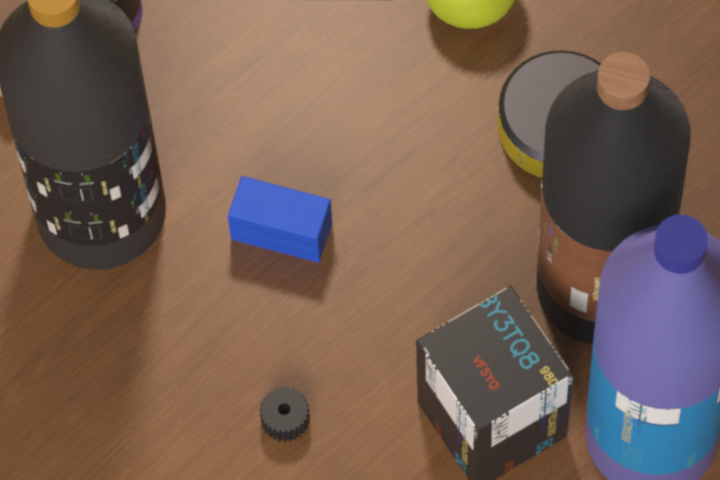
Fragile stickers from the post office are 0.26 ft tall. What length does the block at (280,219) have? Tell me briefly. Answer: 0.2 ft or so.
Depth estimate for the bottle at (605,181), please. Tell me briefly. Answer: 6.7 ft or so.
